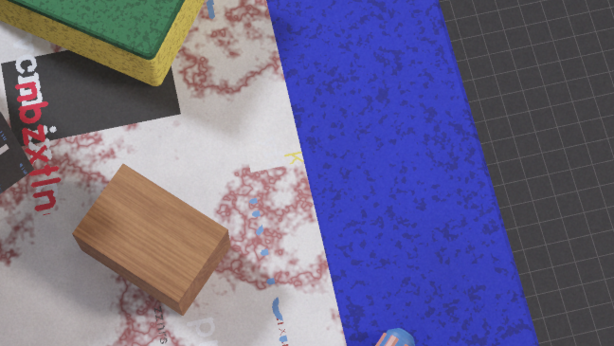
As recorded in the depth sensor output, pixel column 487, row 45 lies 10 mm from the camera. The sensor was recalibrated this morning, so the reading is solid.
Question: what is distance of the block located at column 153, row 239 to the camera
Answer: 541 mm

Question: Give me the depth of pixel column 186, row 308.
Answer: 555 mm

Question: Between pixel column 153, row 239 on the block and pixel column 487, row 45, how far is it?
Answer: 1065 mm

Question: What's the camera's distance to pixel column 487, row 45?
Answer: About 1555 mm, going by the photo. Is 10 mm a typo?

